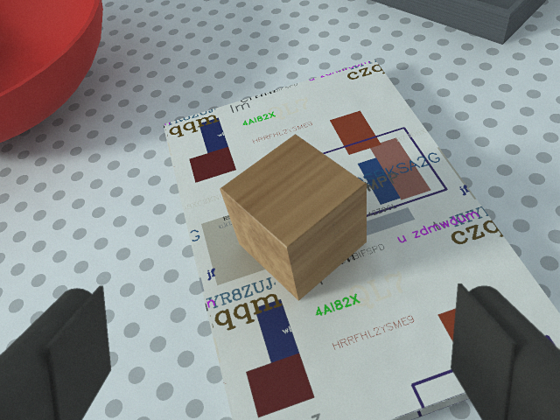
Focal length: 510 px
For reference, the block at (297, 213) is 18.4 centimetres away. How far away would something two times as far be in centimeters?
36.8 centimetres.
